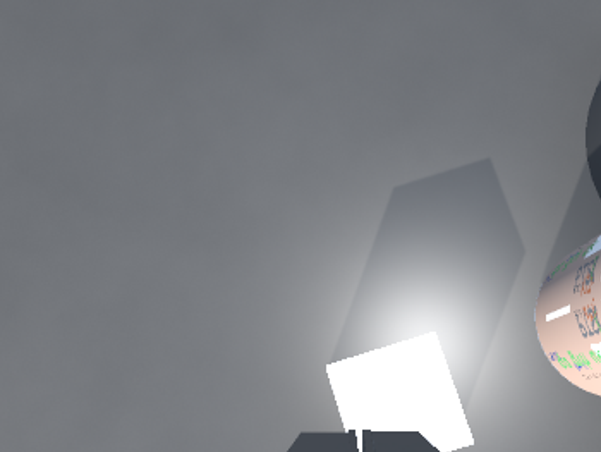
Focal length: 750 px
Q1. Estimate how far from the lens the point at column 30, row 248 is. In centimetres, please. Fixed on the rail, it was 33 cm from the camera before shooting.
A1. 33 cm

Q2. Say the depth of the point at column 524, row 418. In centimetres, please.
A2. 30.5 cm

